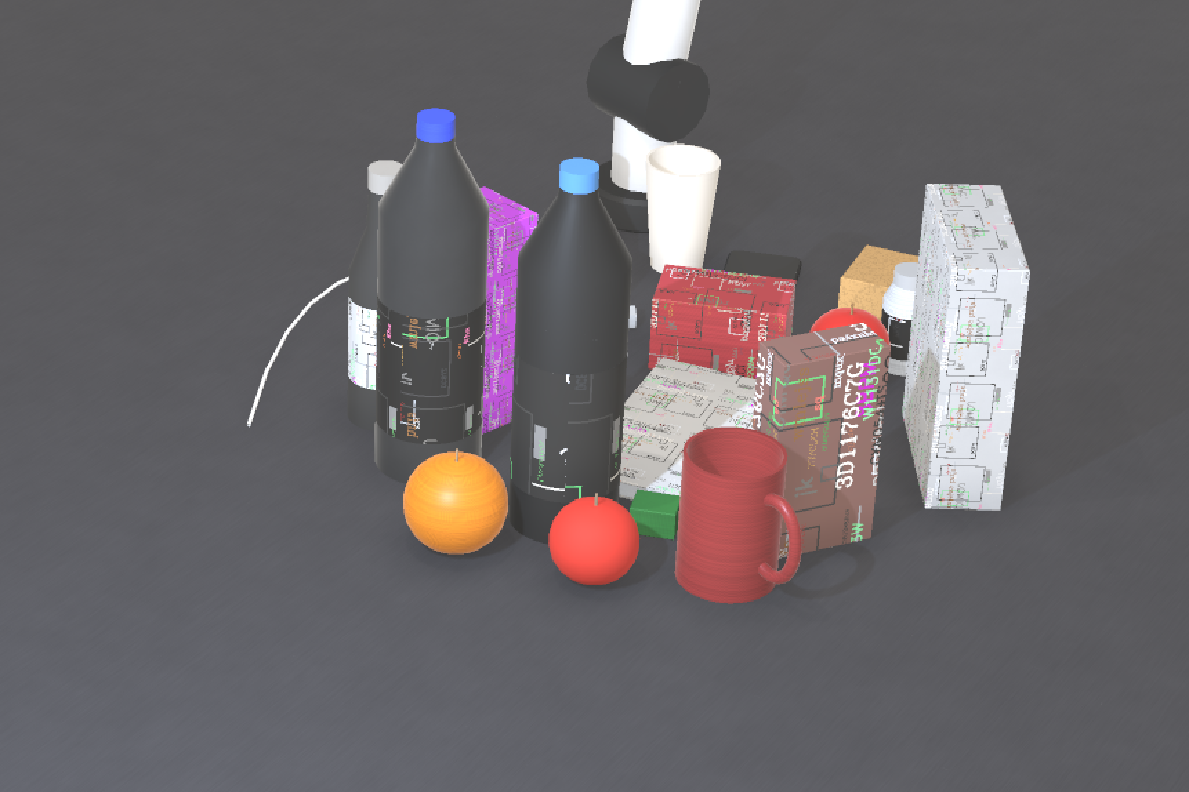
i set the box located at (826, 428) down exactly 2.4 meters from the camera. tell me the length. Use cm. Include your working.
Distance from the camera ≈ 240.0 cm, as given
Endpoints: (808, 551), (825, 330)
Apparent span = sqrt((825 - 808)^2 + (551 - 330)^2) = 222 px
Focal length ≈ 3020 px
Physical span = distance from the camera * apparent span / focal length = 240.0 * 222 / 3020 = 17.6 cm
